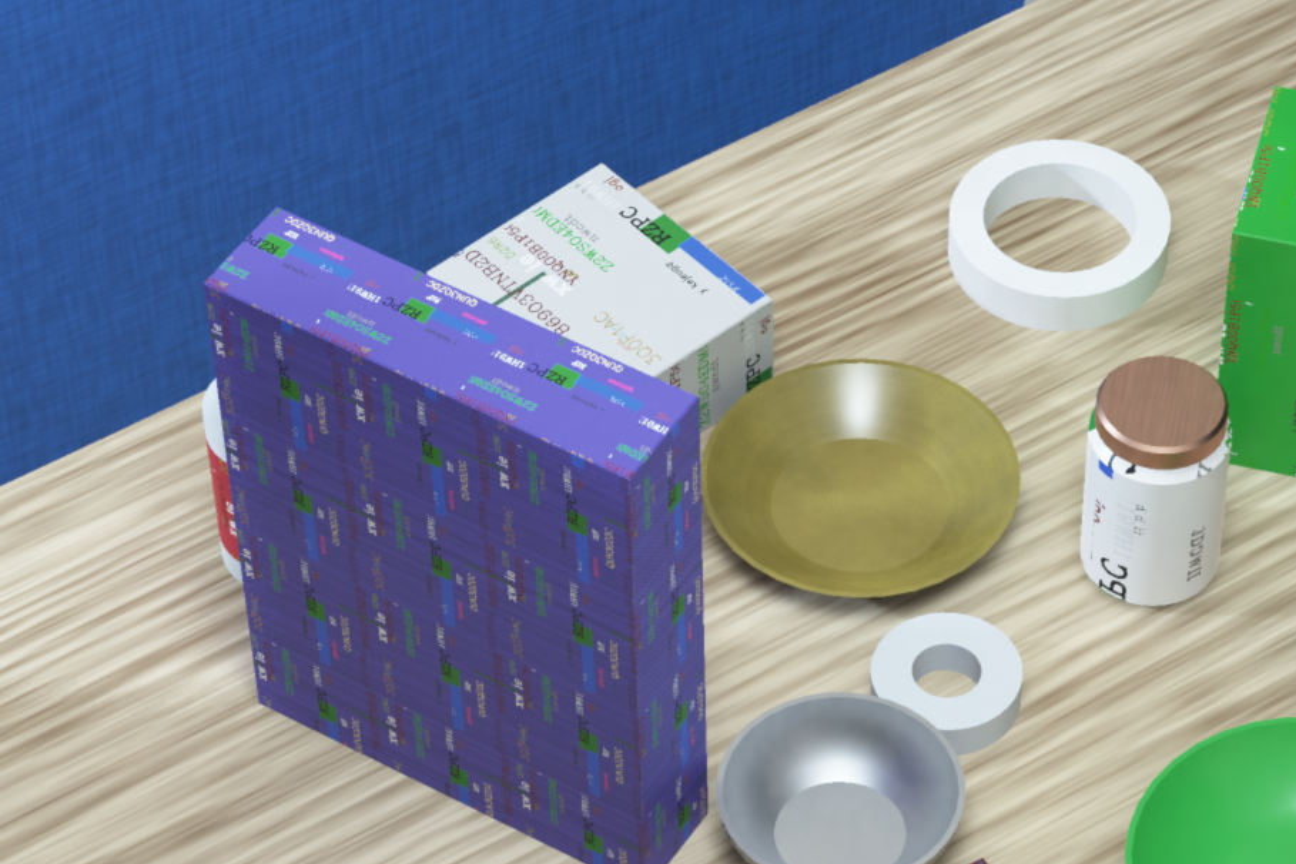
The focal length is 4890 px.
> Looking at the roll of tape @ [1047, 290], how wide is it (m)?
0.11 meters
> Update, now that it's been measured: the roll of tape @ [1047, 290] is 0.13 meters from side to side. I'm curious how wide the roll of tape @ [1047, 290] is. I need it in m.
0.13 meters
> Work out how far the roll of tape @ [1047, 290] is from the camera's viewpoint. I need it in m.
2.88 meters
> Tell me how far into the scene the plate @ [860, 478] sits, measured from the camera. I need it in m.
2.82 meters
